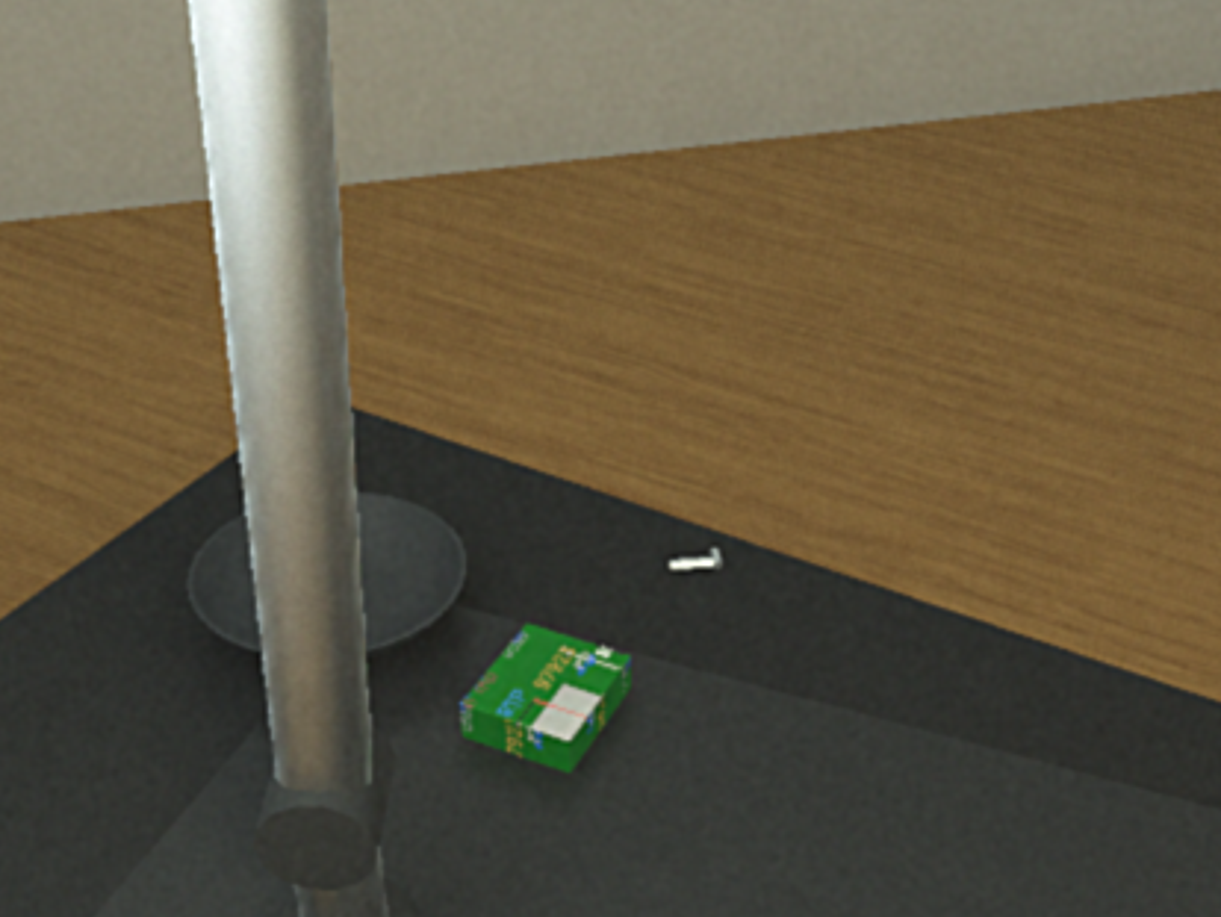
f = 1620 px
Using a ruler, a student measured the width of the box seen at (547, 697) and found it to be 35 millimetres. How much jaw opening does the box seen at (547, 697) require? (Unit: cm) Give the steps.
True size ≈ 3.5 cm (given)
Answer: 3.5 cm
